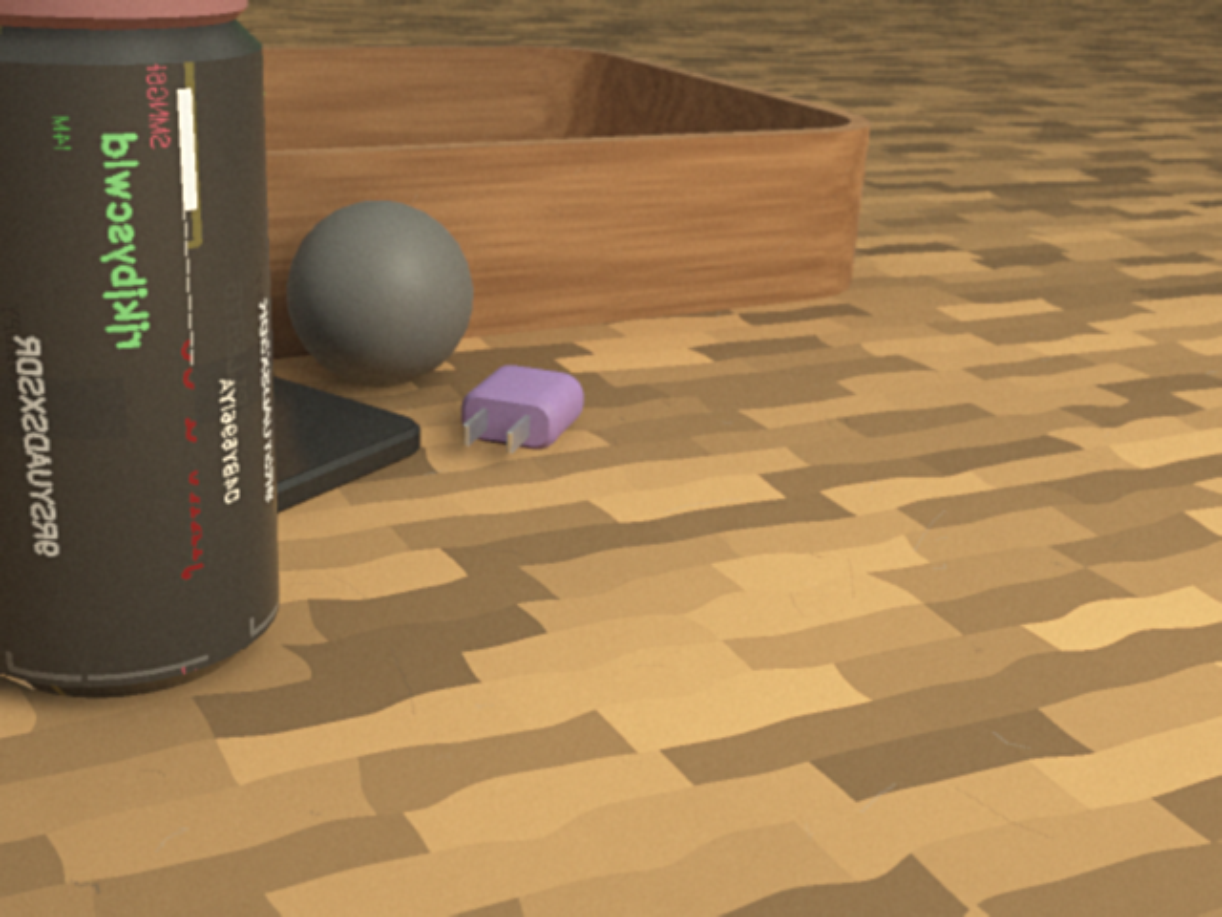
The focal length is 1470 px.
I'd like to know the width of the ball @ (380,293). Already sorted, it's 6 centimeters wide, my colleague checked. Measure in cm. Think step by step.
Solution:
True size = 6.0 cm (from the question)
There's nothing to calculate: the width is 6.0 cm.
